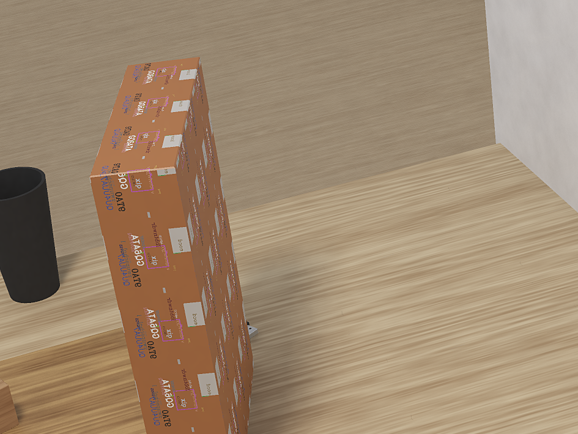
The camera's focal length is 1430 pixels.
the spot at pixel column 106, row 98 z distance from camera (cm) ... 378
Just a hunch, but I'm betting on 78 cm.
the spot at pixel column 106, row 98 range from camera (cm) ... 378
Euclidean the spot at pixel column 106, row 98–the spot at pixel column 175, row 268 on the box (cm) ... 291
